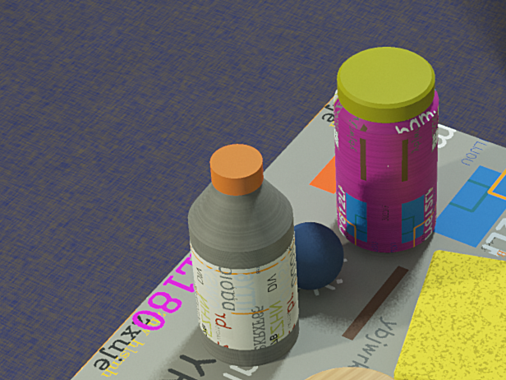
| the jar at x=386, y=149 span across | 6.4 centimetres |
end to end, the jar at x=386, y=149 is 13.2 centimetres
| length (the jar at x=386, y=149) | 13.2 centimetres |
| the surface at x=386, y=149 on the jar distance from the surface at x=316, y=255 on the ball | 7.9 centimetres |
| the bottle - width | 6 centimetres |
